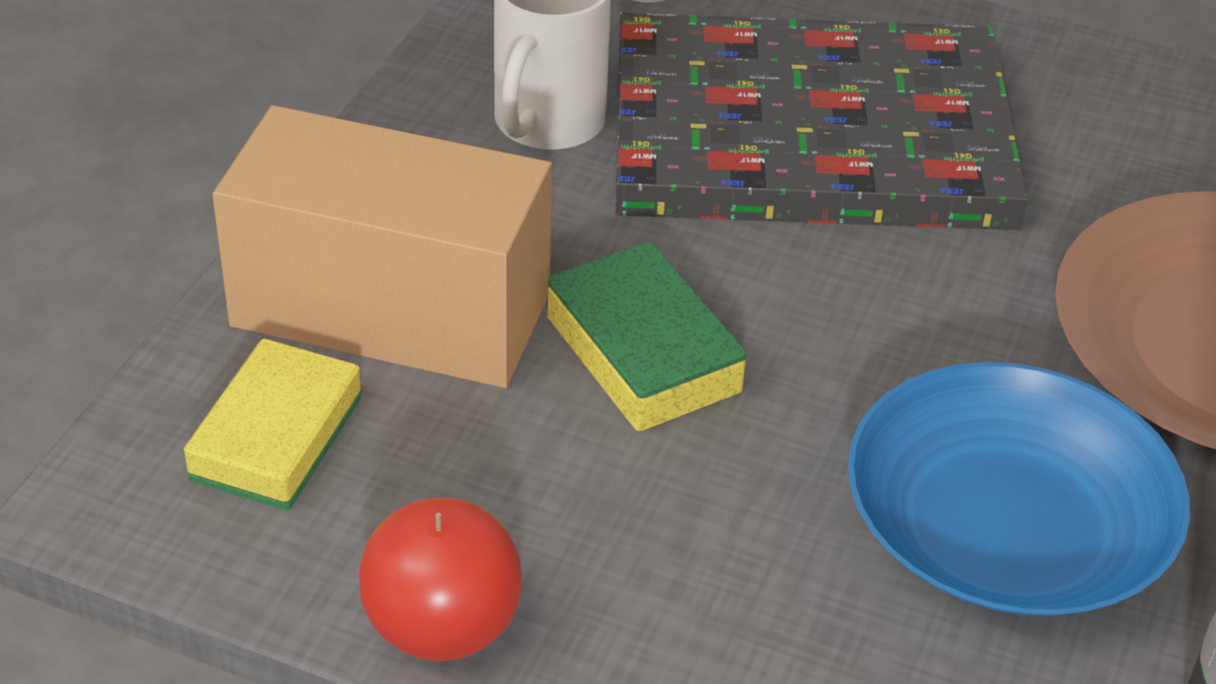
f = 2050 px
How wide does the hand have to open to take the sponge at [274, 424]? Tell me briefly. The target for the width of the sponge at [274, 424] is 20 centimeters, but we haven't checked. Something like 6.4 centimeters.
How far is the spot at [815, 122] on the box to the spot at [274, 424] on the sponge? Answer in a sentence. I get 40.9 centimeters.
